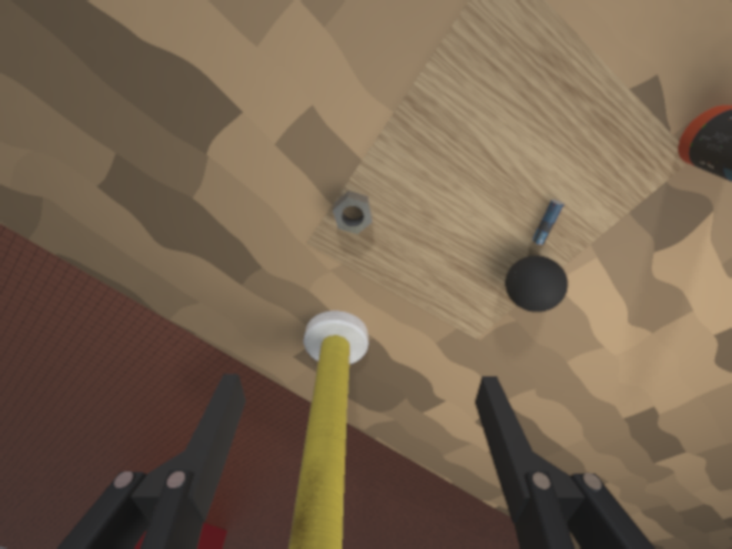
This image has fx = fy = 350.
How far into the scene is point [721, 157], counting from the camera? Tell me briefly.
It's roughly 0.309 m from the lens.

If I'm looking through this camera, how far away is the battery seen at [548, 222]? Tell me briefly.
Looks like 0.388 m.

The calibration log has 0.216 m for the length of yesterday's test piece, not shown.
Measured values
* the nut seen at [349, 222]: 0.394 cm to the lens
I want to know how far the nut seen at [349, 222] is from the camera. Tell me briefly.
Roughly 0.394 m. The 0.394 cm figure must have the wrong number or unit.

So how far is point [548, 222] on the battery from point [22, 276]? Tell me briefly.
I get 1.719 m.

